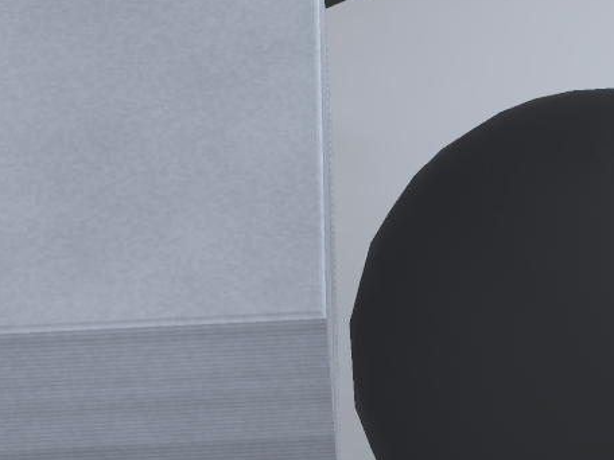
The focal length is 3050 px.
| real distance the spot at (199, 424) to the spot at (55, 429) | 1.6 cm. |
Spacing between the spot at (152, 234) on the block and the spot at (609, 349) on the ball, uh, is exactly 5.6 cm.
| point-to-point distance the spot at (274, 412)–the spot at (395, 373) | 2.1 cm. |
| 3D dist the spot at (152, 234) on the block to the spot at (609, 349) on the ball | 5.6 cm. |
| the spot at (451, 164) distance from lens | 31.9 cm. |
